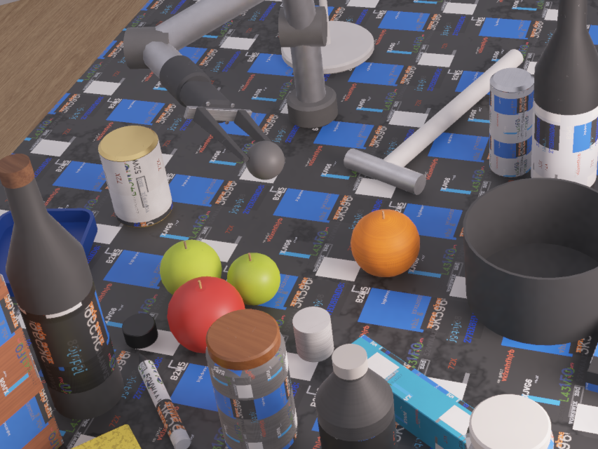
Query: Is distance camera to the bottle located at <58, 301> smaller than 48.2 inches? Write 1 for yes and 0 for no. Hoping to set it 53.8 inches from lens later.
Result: 1
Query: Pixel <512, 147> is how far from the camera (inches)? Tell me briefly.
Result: It's 53.1 inches away.
